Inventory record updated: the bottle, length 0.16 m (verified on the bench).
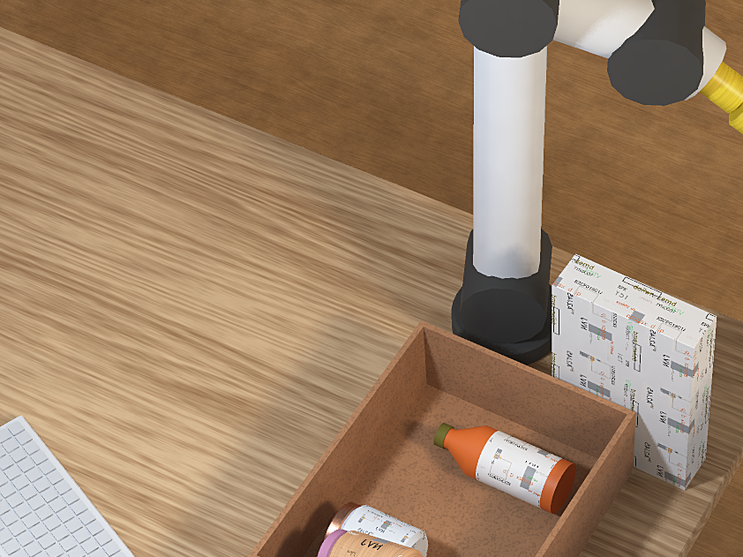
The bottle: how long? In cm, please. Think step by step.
True size ≈ 16.0 cm (as stated)
So the length is 16.0 cm.
